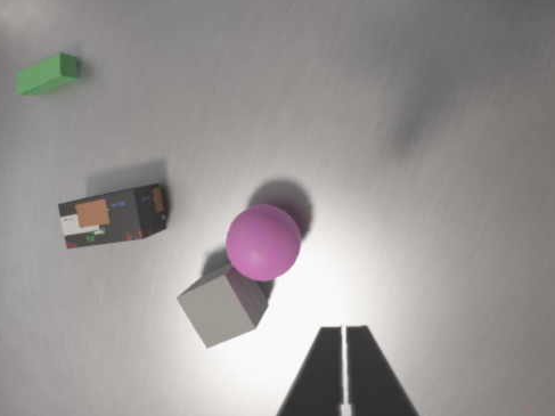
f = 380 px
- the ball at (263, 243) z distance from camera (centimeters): 19.6
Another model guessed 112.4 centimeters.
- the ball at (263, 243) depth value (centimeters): 19.6
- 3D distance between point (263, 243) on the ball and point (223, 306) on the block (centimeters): 4.7
